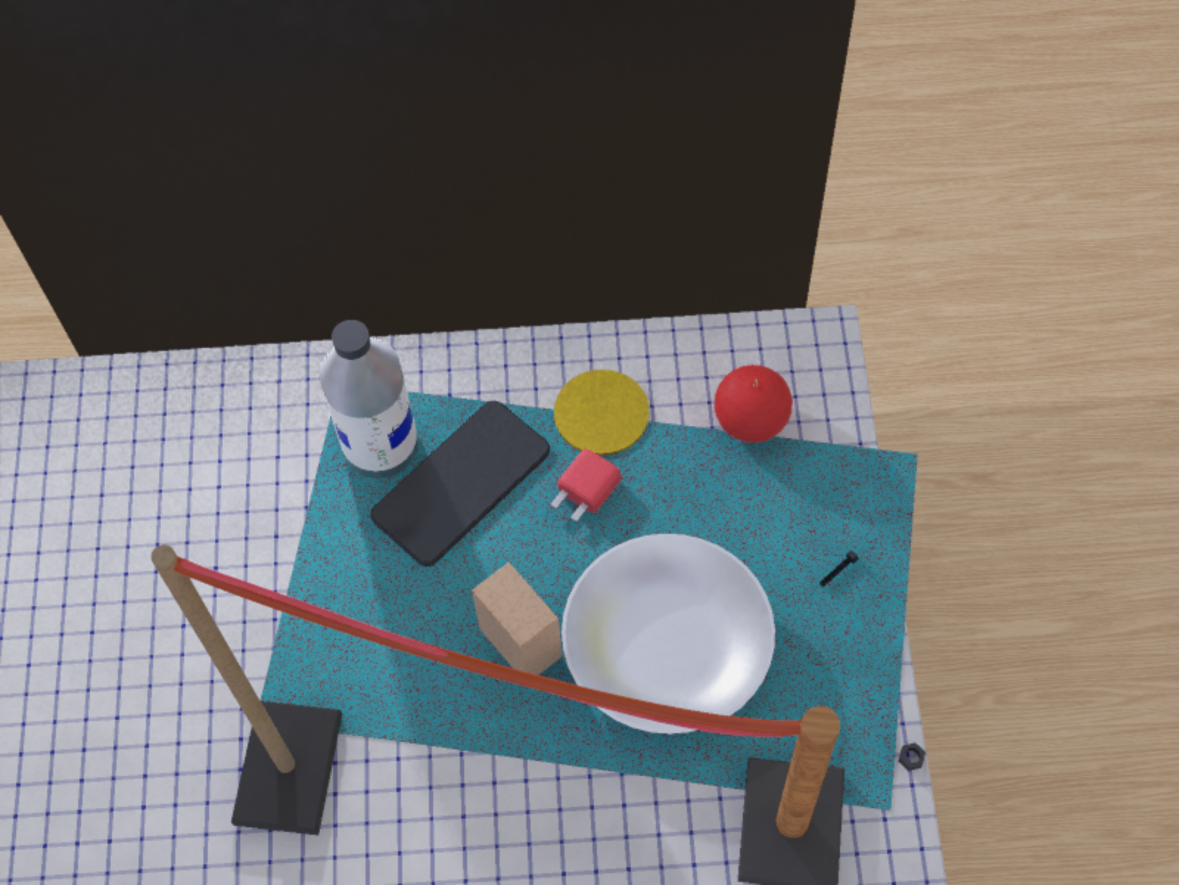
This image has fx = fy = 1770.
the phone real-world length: 16 centimeters
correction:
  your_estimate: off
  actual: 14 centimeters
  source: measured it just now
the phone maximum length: 14 centimeters
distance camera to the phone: 139 centimeters
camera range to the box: 126 centimeters
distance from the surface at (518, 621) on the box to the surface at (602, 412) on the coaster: 23 centimeters
